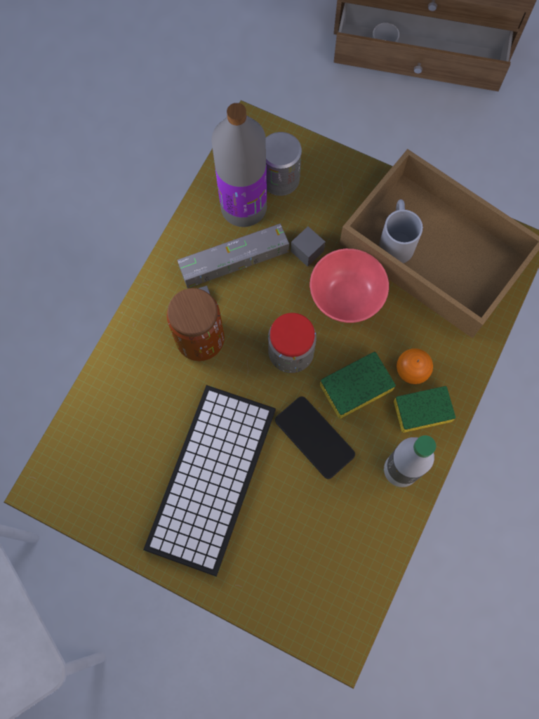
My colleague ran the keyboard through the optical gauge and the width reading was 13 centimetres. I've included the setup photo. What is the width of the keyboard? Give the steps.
Physical size ≈ 13.0 cm (from the question)
There's nothing to calculate: the width is 13.0 cm.
